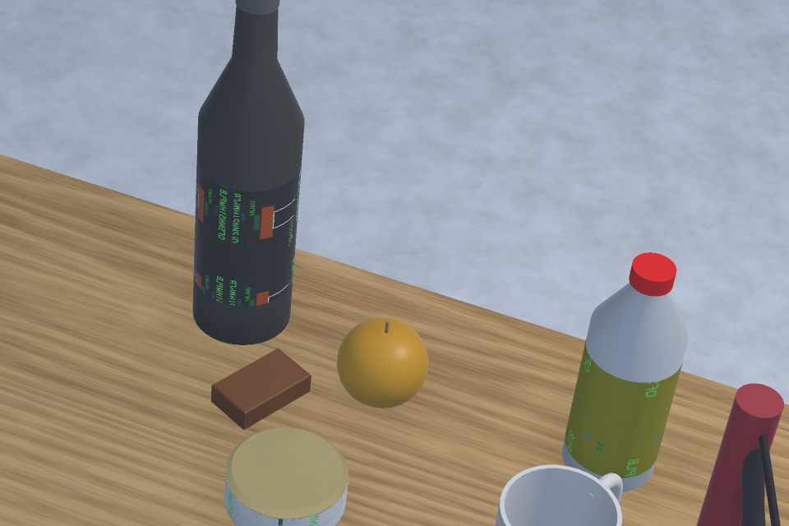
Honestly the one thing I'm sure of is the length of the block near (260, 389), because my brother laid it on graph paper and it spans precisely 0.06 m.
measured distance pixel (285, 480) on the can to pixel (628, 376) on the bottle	0.22 m
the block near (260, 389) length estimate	0.06 m
